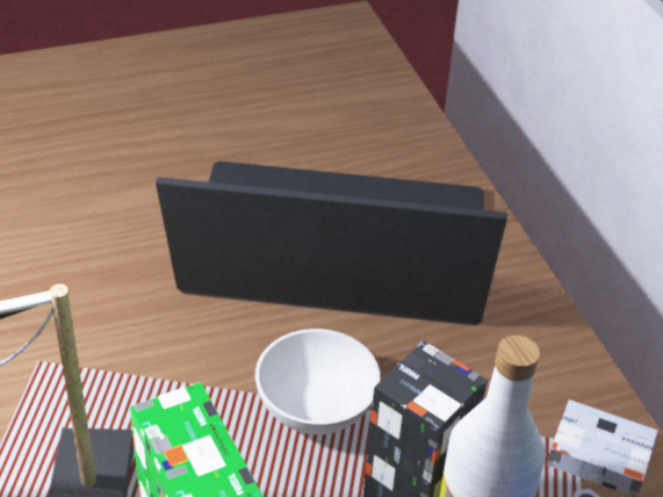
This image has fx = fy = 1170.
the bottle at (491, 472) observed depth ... 90.8 cm
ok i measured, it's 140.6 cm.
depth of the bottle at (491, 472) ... 140.6 cm
